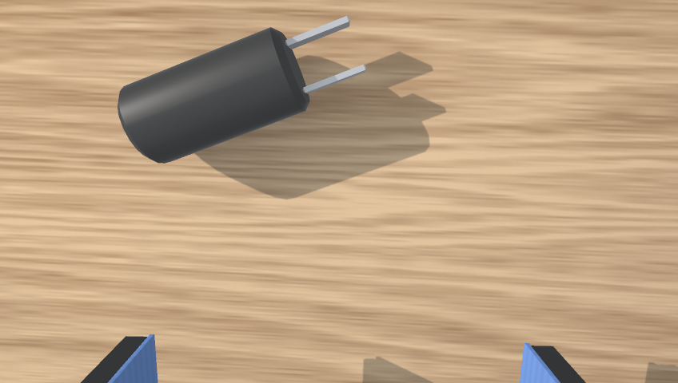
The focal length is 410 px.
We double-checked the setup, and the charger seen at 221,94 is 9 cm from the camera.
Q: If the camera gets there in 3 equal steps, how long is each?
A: Going by the figure you gave, it's 3 cm.
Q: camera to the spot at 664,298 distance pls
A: Measured from the camera, the spot at 664,298 is 12 cm away.
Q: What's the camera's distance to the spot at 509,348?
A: Measured from the camera, the spot at 509,348 is 12 cm away.
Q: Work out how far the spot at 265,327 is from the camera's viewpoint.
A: The spot at 265,327 has a depth from the camera of 13 cm.
